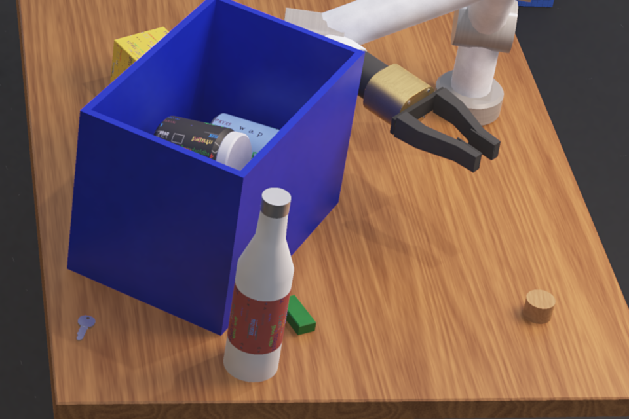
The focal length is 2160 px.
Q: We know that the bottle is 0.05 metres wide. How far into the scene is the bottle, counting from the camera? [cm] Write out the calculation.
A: Physical size = 5.0 cm (from the question)
Endpoints: (235, 280), (290, 289)
Size in the image = sqrt((290 - 235)^2 + (289 - 280)^2) = 56 px
Distance from the camera = focal length * physical size / size in the image = 2160 * 5.0 / 56 = 192.9 cm
